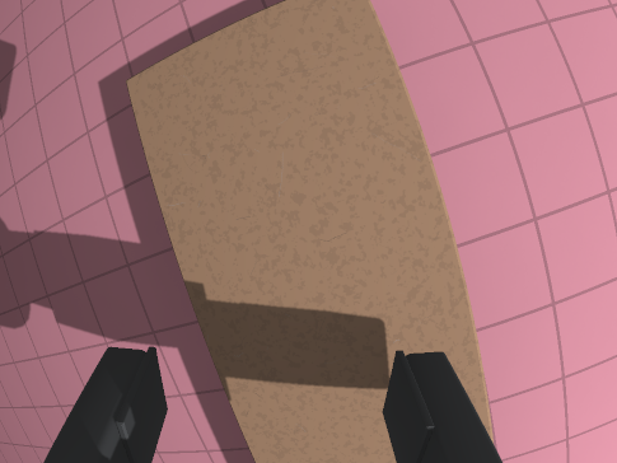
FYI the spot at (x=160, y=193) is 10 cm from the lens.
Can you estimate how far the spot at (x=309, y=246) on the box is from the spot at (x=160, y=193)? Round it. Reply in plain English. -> It comes to 4 cm.
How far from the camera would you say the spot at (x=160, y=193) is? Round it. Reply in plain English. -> It's 10 cm.
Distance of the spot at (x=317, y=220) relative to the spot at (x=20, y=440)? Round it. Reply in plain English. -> Straight line: 22 cm.
